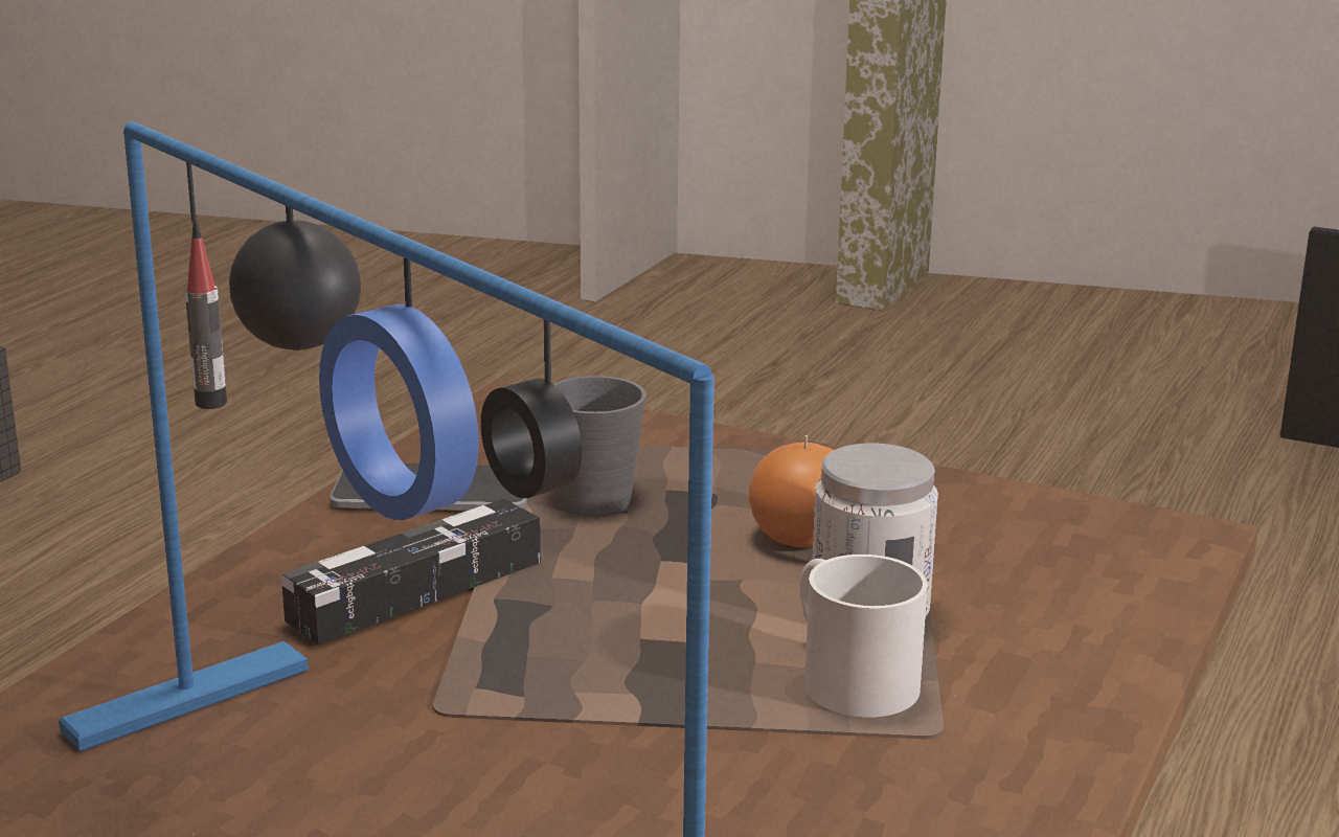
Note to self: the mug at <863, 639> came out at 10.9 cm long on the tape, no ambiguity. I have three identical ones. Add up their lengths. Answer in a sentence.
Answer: That would be 32.7 cm.
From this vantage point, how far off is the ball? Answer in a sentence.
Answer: It's 95.4 cm away.
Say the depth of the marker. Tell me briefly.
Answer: 107.9 cm from the camera.
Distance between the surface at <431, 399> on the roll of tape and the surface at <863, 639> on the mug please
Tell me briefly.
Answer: 43.8 cm
